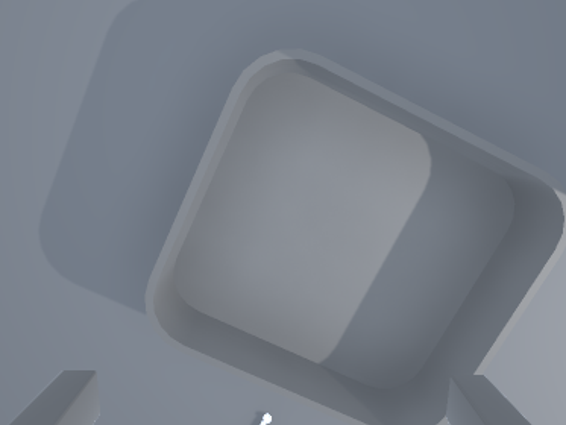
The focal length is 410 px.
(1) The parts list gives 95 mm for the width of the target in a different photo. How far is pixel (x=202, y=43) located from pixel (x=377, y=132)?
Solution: My estimate is 96 mm.
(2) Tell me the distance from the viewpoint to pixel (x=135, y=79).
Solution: Close to 200 mm.
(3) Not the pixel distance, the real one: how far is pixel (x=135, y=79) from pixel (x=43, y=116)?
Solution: About 51 mm apart.
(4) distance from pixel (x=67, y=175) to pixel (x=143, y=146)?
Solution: Looks like 43 mm.
